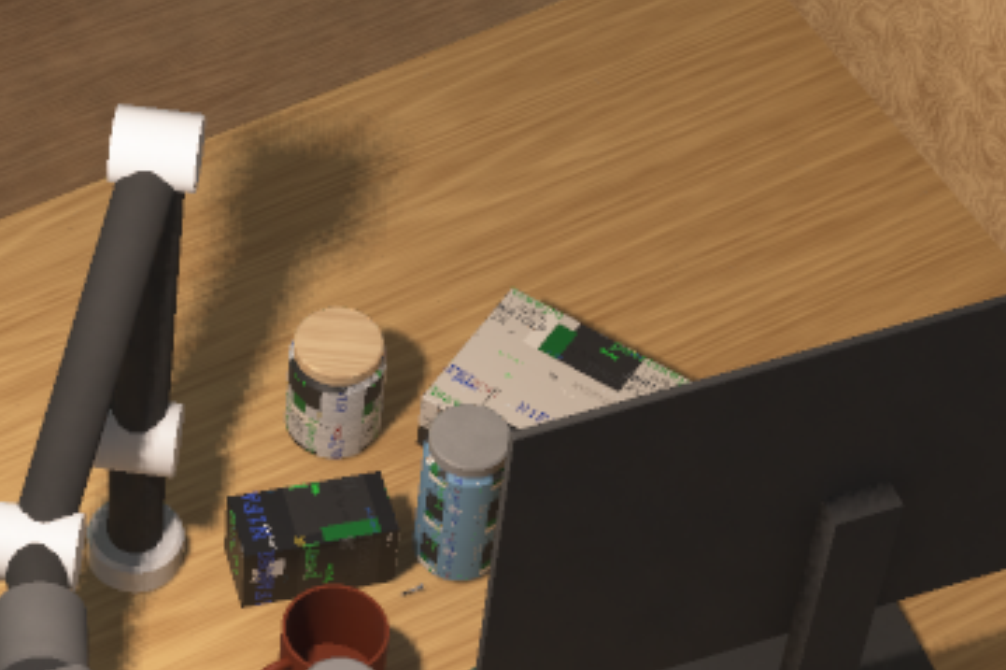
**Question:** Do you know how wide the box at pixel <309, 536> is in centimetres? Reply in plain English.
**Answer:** The true width of the box at pixel <309, 536> is 8 centimetres.

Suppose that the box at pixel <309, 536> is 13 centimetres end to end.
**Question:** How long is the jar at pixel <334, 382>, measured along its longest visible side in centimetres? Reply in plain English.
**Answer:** The true length of the jar at pixel <334, 382>, not its pixel size, is 12 centimetres.

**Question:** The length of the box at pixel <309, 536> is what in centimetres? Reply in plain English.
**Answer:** The overall length of the box at pixel <309, 536> works out to 13 centimetres.

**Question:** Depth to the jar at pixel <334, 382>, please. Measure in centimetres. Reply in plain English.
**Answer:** The z-distance from the camera to the jar at pixel <334, 382> is 309 centimetres.

